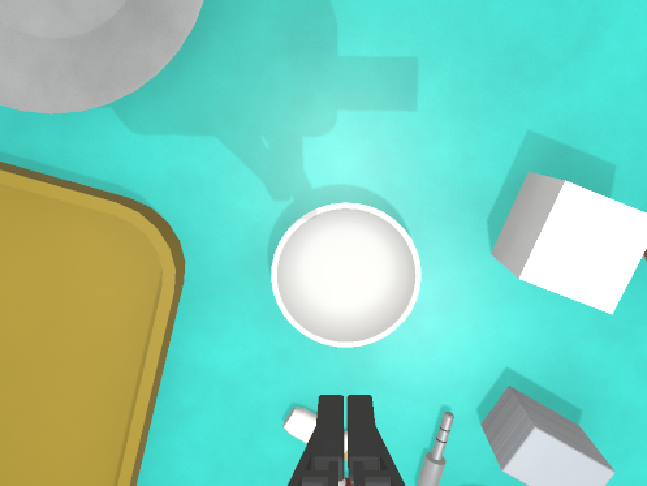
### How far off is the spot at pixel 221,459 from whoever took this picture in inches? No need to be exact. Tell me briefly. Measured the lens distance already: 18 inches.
The depth of the spot at pixel 221,459 is 18 inches.

